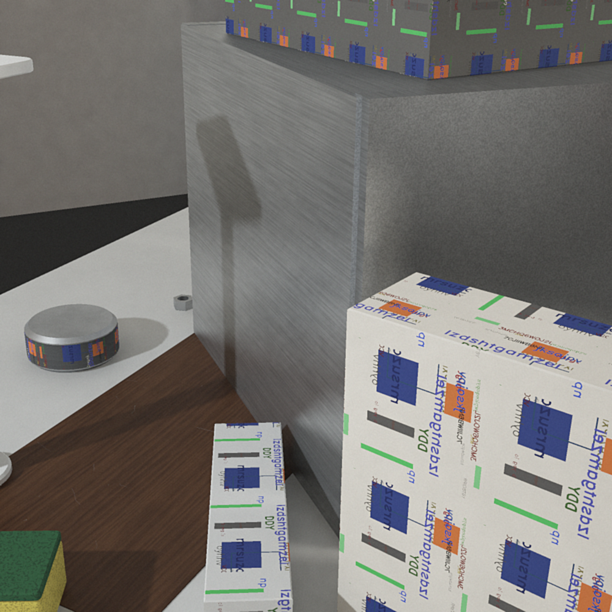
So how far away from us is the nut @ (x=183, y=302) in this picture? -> 0.946 meters.
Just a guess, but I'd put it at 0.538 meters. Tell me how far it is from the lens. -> 0.946 meters.
